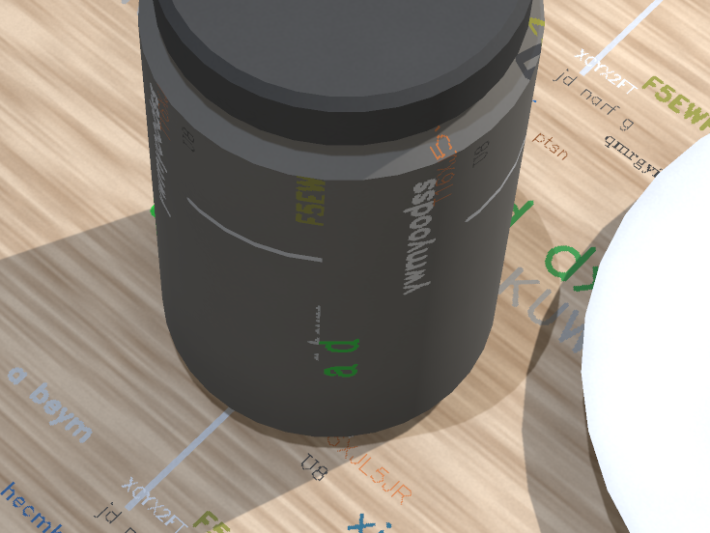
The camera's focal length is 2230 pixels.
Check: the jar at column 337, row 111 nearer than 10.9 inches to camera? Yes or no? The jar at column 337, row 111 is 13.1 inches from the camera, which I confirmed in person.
No.
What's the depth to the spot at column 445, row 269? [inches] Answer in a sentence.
The camera is 15 inches from the spot at column 445, row 269.
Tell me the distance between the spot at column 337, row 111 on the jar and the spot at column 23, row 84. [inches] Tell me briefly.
6 inches
